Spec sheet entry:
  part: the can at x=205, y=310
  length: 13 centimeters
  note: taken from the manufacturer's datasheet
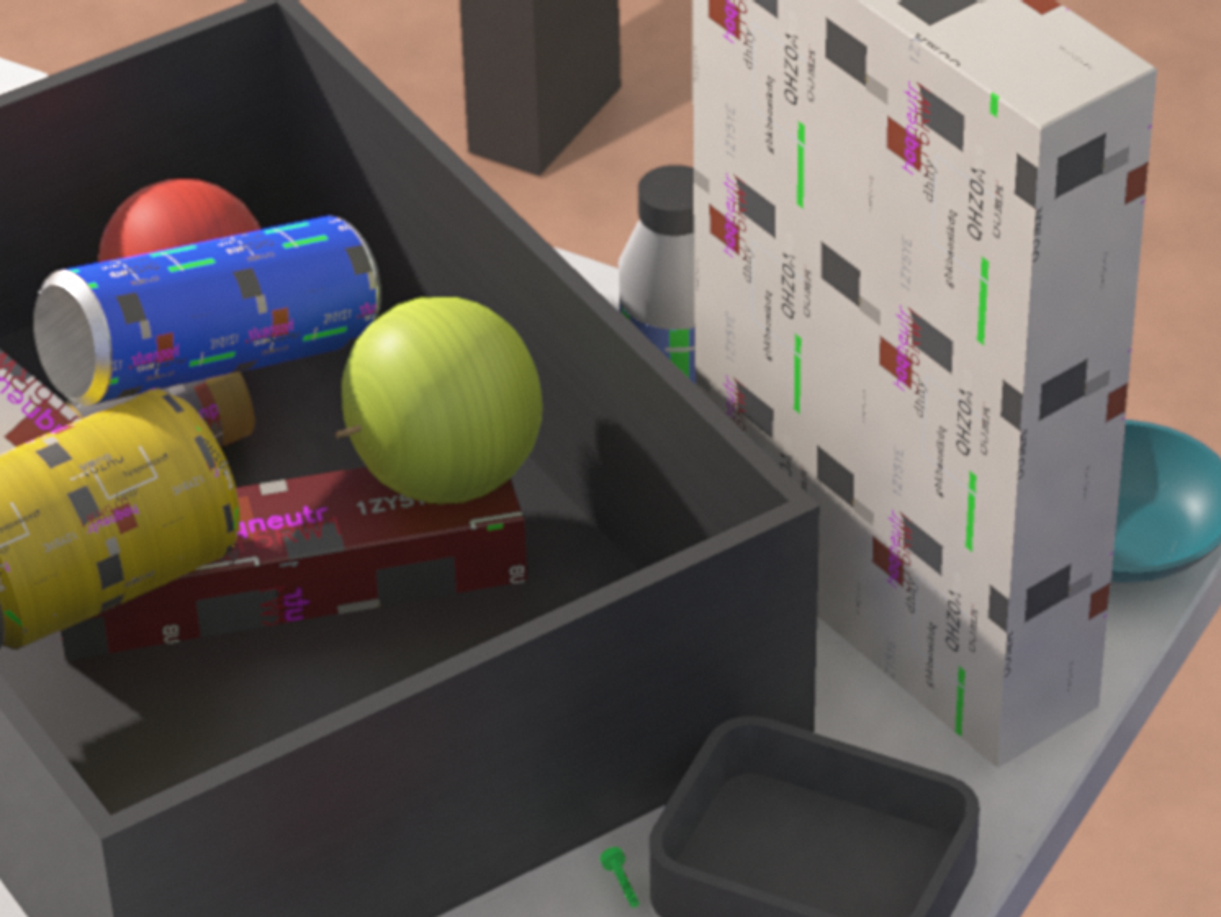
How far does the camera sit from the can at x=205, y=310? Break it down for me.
Actual span = 13.0 cm (from the question)
Edges: (38, 345), (377, 277)
Apparent span = sqrt((377 - 38)**2 + (345 - 277)**2) = 346 px
Focal length ~ 4020 px
Distance = focal length * actual span / apparent span = 4020 * 13.0 / 346 = 151.0 cm
